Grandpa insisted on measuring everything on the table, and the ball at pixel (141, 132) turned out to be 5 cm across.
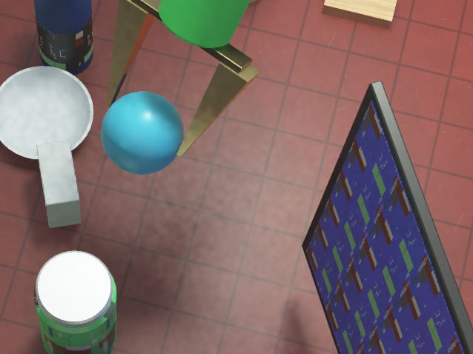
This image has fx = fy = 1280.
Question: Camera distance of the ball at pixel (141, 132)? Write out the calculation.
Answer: True size = 5.0 cm, as given
Endpoints: (104, 118), (179, 146)
Size in pixels = sqrt((179 - 104)**2 + (146 - 118)**2) = 80 px
Depth = focal length * true size / size in pixels = 1280 * 5.0 / 80 = 80.0 cm
